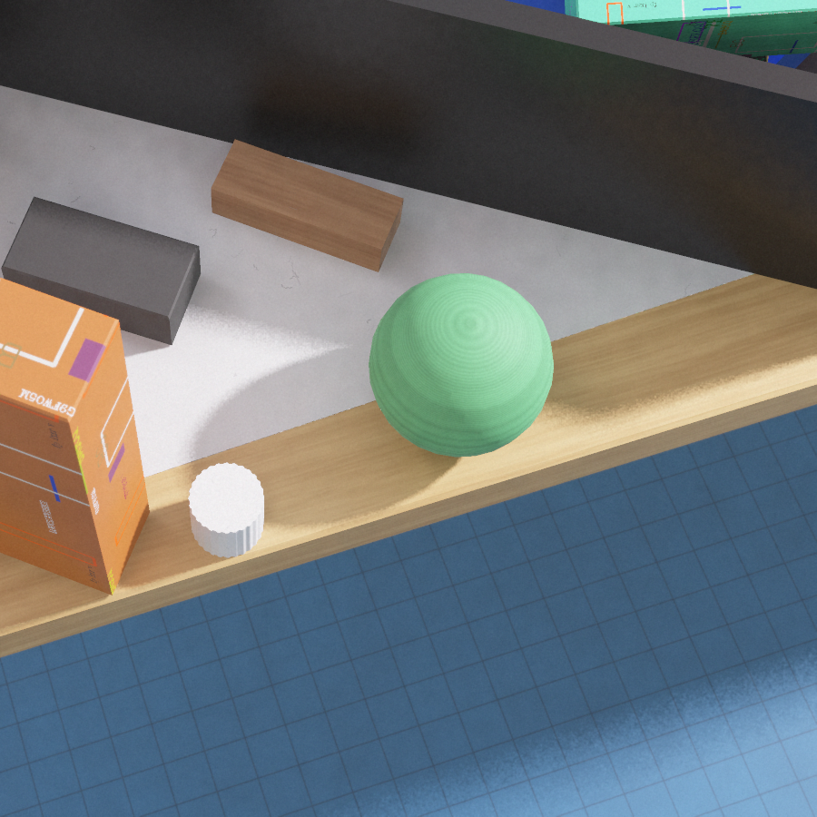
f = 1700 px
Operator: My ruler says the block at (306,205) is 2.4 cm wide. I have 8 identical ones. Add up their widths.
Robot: 19.2 cm
